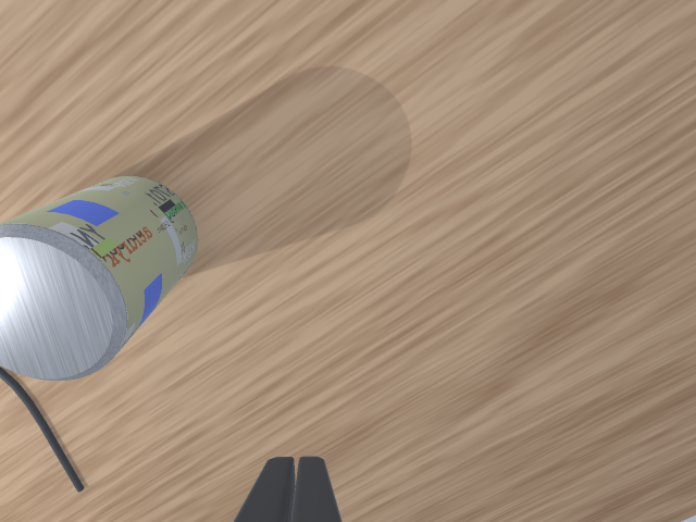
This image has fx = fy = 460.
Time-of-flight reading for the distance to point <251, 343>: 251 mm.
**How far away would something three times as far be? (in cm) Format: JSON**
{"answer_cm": 75.3}

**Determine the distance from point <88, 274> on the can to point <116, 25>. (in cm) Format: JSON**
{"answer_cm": 11.8}

